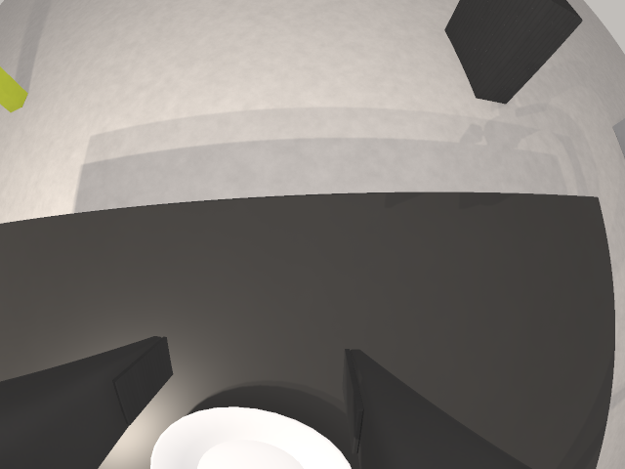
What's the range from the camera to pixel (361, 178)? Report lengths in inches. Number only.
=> 38
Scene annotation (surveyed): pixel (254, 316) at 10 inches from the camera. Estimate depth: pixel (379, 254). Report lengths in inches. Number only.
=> 11
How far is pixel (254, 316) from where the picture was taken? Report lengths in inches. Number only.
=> 10
